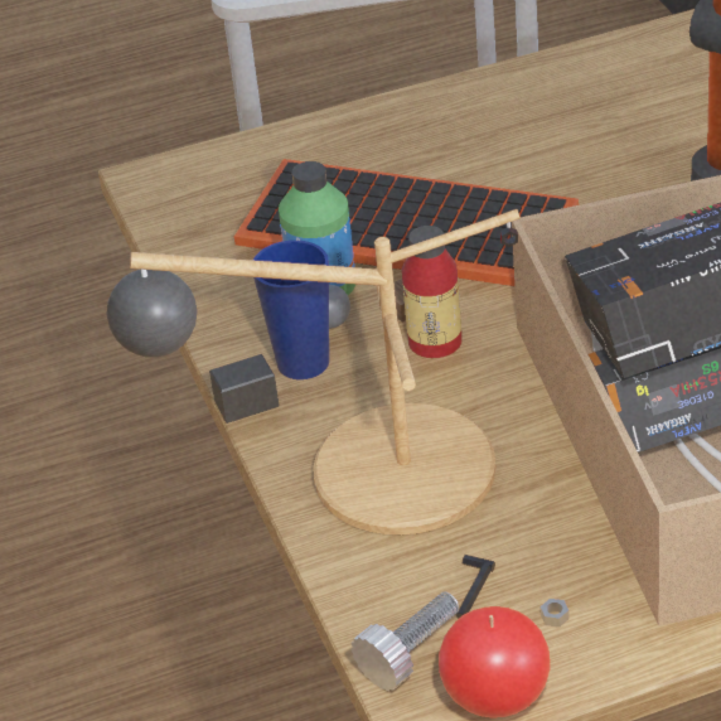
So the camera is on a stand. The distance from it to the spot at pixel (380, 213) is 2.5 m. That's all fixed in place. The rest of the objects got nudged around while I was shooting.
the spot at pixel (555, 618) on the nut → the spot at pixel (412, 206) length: 0.7 m
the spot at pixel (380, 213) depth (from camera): 2.5 m
